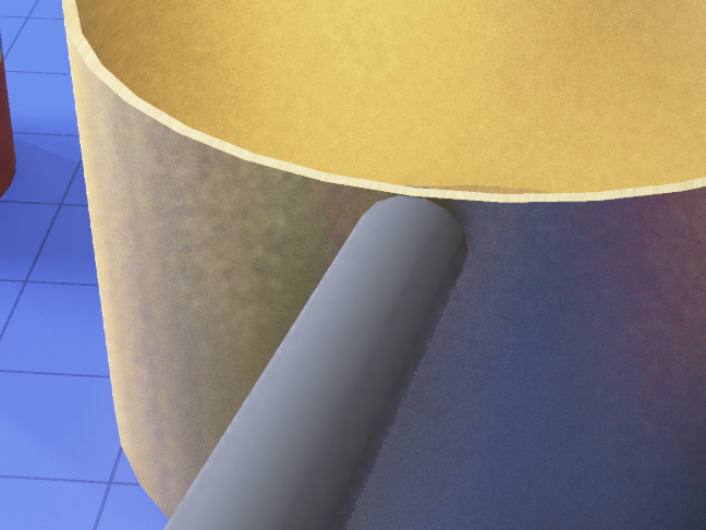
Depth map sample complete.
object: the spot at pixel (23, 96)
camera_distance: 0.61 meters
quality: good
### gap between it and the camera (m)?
0.61

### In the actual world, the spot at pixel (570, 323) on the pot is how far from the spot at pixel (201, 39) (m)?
0.177

